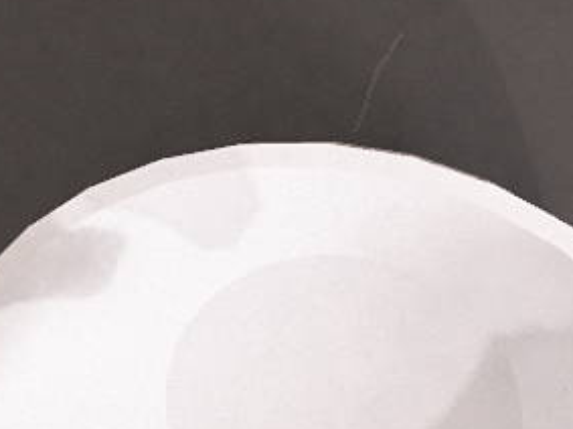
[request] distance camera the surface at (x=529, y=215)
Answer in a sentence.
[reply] Measured from the camera, the surface at (x=529, y=215) is 11 cm away.
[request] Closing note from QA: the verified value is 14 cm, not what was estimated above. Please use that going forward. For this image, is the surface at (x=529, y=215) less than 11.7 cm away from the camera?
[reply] Nope.
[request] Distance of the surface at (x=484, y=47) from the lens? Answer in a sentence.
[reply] The surface at (x=484, y=47) is at a depth of 17.9 cm.
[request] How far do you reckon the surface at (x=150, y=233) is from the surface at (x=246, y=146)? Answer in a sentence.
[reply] As the crow flies, the surface at (x=150, y=233) to the surface at (x=246, y=146) is 4.4 cm.
